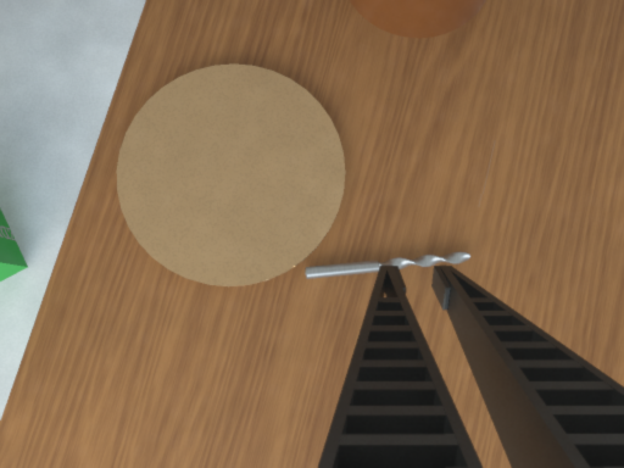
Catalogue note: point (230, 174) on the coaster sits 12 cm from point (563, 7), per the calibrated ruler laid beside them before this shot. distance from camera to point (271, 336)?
That's 16 cm.
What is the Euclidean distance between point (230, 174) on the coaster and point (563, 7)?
12 cm, as you mentioned.
